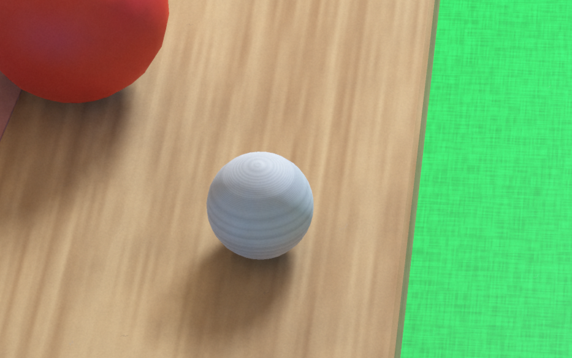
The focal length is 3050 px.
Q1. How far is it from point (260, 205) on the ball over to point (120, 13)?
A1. 108 millimeters

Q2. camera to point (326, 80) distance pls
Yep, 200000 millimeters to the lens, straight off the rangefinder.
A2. That 200000 millimeters doesn't fit this picture. I'd estimate 1220 millimeters.

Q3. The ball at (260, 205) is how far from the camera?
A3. 1113 millimeters

